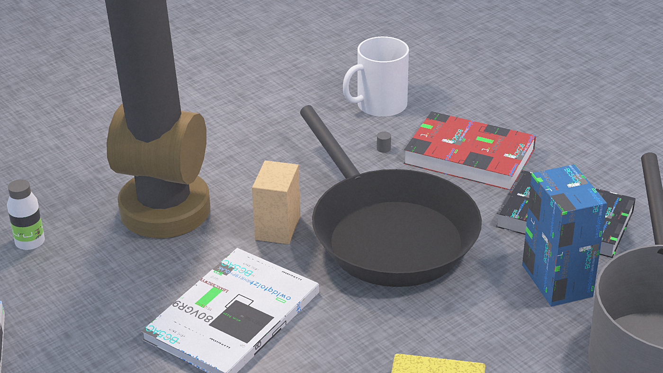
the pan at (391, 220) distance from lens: 1.8 m
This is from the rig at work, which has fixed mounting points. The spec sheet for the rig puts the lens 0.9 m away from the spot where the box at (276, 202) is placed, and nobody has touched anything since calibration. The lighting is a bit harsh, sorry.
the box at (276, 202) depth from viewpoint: 0.9 m
